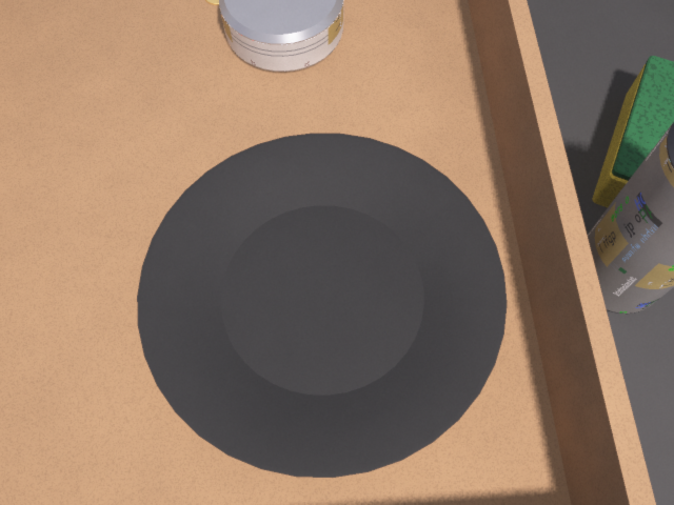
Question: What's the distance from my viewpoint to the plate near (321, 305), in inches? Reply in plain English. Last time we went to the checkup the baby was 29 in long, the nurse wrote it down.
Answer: Roughly 14.9 in from the viewpoint.

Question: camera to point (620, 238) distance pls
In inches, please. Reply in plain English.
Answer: Depth: 12.9 in.

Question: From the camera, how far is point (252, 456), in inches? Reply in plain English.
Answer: 13 in, roughly.

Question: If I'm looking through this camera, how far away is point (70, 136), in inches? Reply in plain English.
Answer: Its depth is about 17.1 in.

